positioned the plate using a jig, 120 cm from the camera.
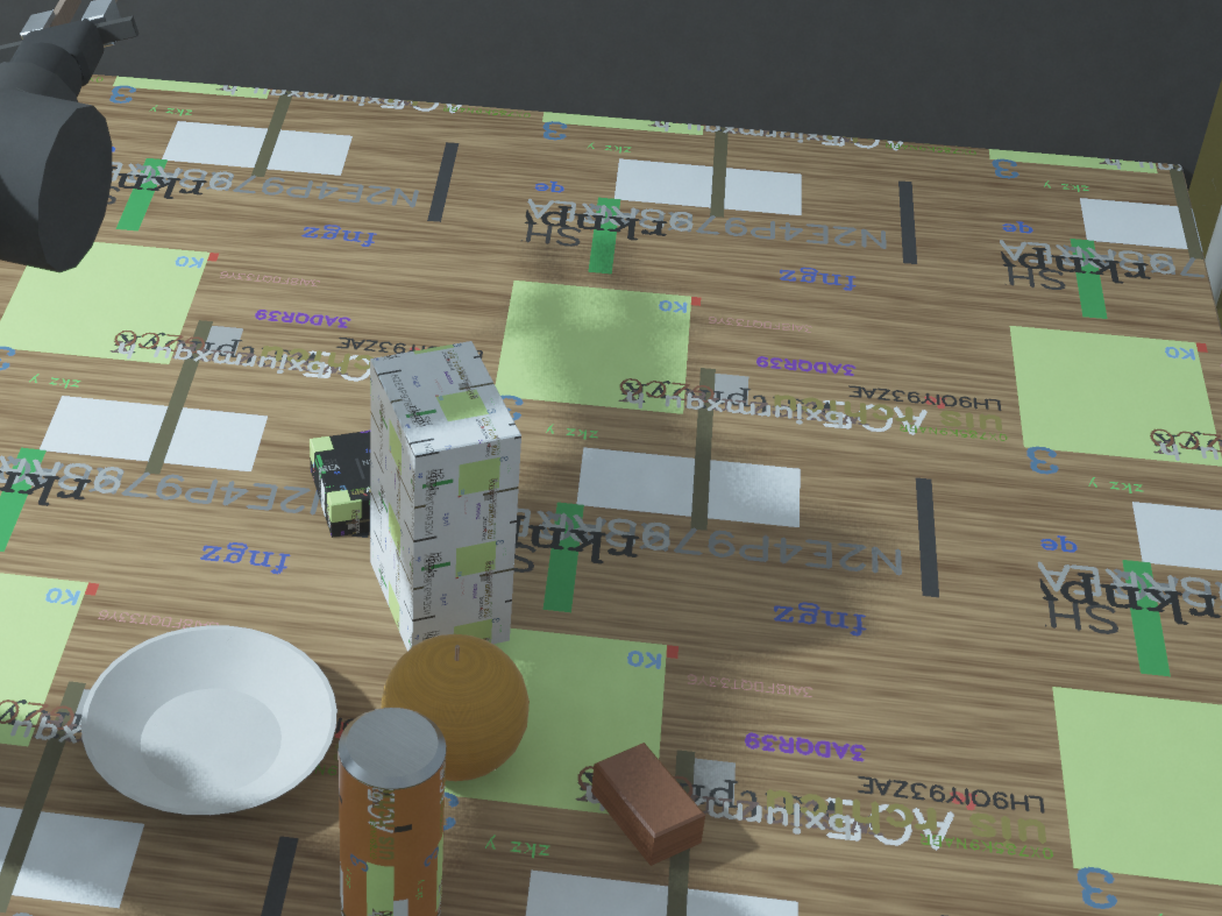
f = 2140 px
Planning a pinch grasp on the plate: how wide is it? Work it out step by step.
Distance from the camera ≈ 120.0 cm (given)
Opposite edges: (82, 719), (335, 719)
Size in the image = 335 − 82 = 253 px
True size = distance from the camera × size in the image ÷ focal length = 120.0 × 253 ÷ 2140 = 14.2 cm
